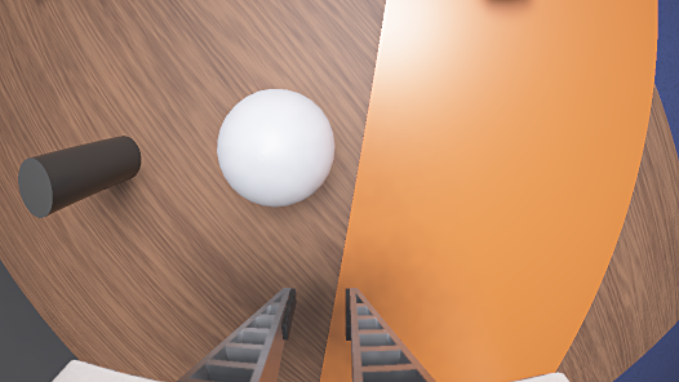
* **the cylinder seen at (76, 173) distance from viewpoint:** 13.3 centimetres
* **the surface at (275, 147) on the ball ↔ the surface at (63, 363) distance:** 53.3 centimetres
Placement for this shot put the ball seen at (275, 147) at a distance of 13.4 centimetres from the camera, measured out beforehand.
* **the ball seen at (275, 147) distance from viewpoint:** 13.4 centimetres
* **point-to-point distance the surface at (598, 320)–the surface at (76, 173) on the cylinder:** 38.2 centimetres
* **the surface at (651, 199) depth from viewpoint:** 19 centimetres
